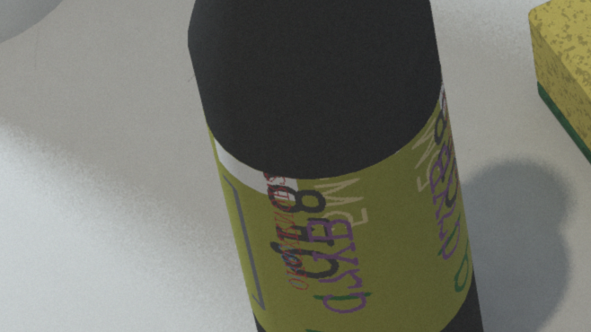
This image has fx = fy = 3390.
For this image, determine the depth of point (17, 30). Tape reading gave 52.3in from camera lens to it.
52.3in.

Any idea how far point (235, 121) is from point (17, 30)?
11.4in.

